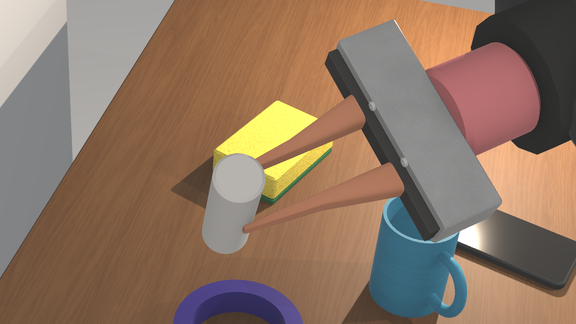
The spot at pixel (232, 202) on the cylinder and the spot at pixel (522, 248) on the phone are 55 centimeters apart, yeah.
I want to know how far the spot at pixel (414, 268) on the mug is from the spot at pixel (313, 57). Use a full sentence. The spot at pixel (414, 268) on the mug and the spot at pixel (313, 57) are 40.8 centimeters apart.
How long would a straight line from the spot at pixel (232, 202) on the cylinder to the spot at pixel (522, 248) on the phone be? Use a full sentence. The spot at pixel (232, 202) on the cylinder and the spot at pixel (522, 248) on the phone are 55 centimeters apart.
